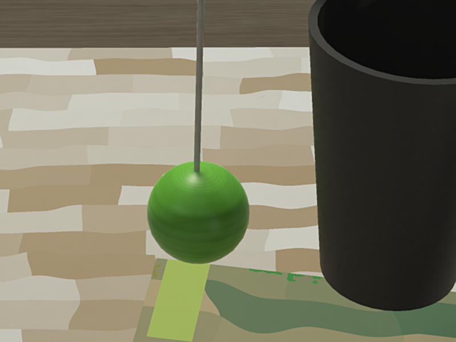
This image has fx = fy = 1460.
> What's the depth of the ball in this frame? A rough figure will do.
I'd estimate 55 centimetres.
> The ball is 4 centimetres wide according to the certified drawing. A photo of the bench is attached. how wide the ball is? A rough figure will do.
4 centimetres
